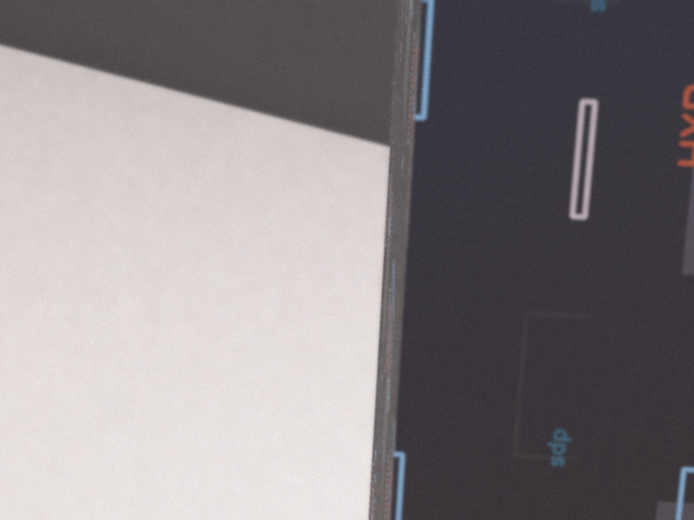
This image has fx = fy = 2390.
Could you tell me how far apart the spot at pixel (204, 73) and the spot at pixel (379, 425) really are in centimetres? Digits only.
337.5

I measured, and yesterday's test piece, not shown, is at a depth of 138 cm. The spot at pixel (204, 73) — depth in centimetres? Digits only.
382.4

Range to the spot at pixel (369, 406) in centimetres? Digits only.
275.6

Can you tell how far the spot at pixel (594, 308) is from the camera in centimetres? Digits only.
33.9

